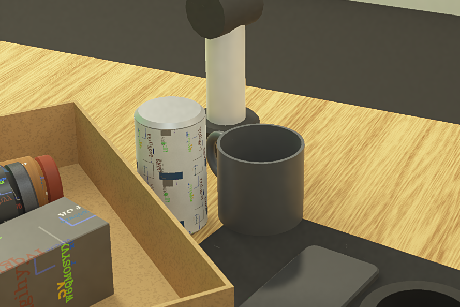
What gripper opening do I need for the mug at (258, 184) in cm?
8.2cm
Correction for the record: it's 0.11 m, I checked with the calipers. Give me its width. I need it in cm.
11cm
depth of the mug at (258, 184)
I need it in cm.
141cm
